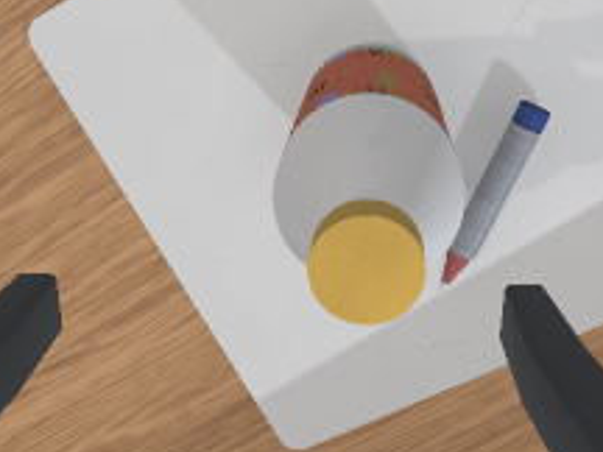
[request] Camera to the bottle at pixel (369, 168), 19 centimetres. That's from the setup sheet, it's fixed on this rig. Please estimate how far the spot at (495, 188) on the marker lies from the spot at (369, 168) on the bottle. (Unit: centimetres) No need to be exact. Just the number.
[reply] 13
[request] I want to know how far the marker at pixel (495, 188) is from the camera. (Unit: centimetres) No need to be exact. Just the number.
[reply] 31
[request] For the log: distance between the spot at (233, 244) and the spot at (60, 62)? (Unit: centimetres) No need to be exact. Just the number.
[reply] 9
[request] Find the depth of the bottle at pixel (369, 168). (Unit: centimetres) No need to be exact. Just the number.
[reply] 19
